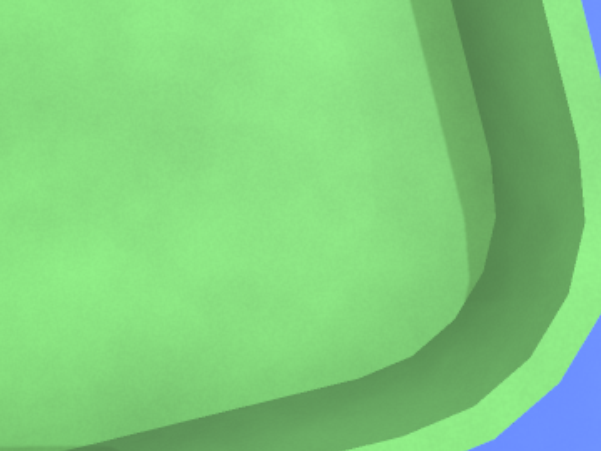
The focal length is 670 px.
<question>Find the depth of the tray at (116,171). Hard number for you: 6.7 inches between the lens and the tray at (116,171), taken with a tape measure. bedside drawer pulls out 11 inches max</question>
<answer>It's 6.7 inches away.</answer>
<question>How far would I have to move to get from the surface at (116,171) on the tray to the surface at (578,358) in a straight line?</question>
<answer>I get 5.2 inches.</answer>
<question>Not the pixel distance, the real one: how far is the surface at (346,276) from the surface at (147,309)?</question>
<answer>I get 2.1 inches.</answer>
